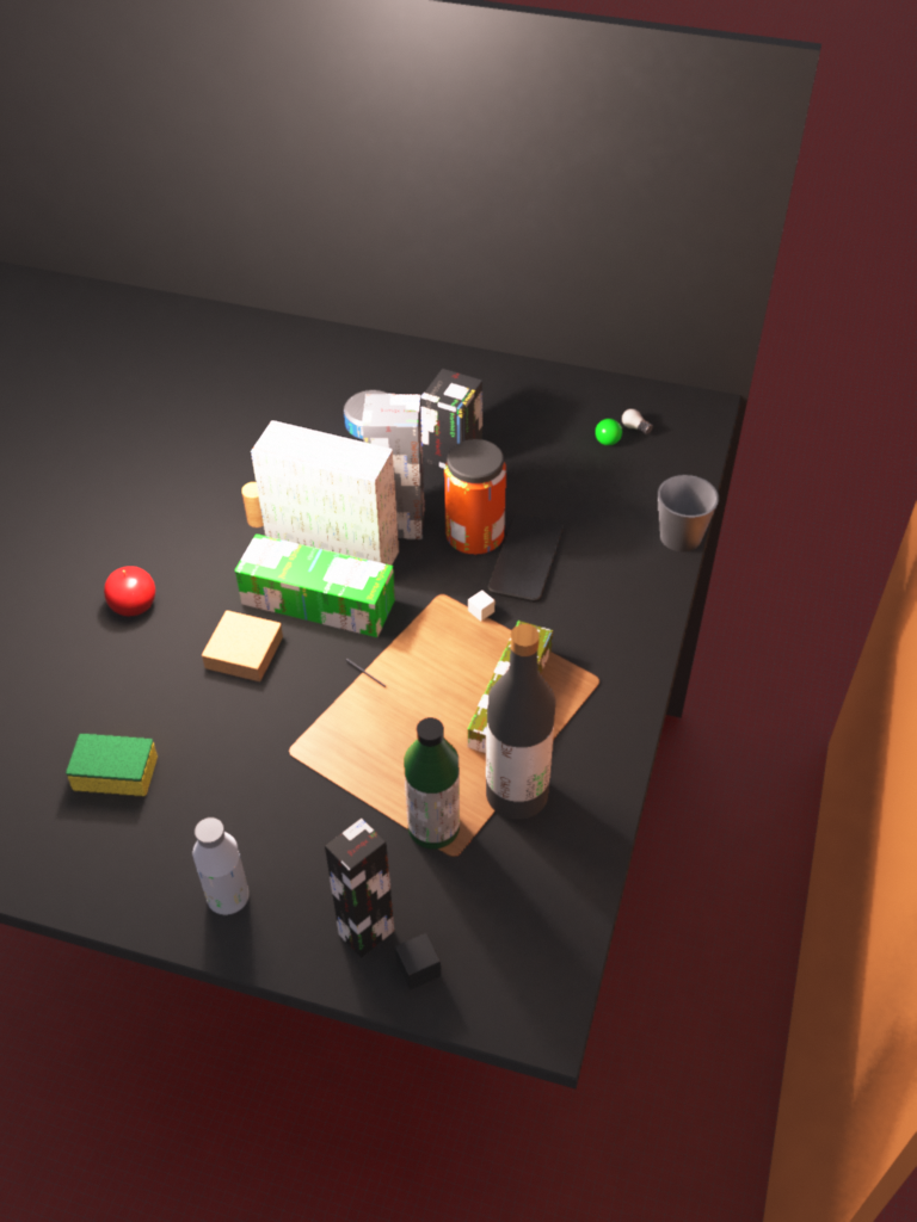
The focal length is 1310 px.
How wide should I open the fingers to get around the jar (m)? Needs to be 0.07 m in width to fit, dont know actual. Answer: 0.08 m
